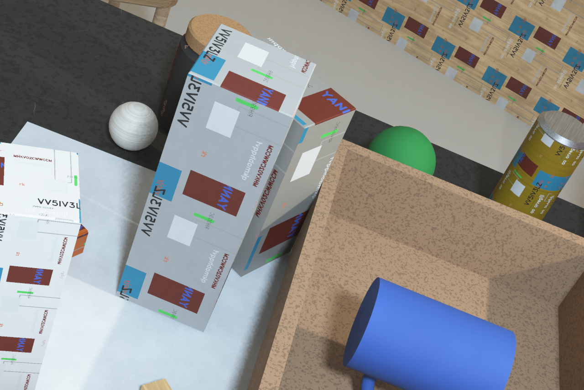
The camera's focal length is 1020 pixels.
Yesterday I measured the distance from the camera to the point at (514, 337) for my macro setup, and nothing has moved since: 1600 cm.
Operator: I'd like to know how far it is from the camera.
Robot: Roughly 71.9 cm. The 1600 cm figure must have the wrong number or unit.
